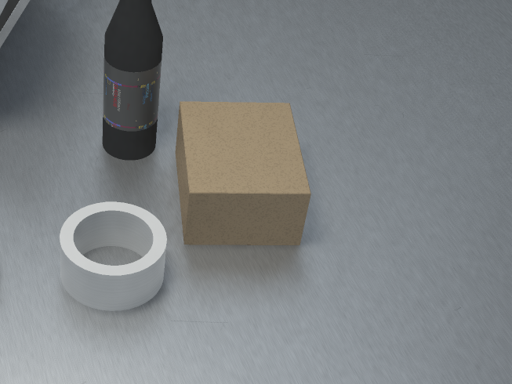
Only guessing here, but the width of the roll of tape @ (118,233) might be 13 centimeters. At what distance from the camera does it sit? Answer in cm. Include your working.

Real span ≈ 9.7 cm
Endpoints: (60, 256), (165, 256)
Span in pixels = 165 − 60 = 105 px
Focal length ≈ 1010 px
Distance from the camera = focal length × real span ÷ span in pixels = 1010 × 9.7 ÷ 105 = 93.3 cm
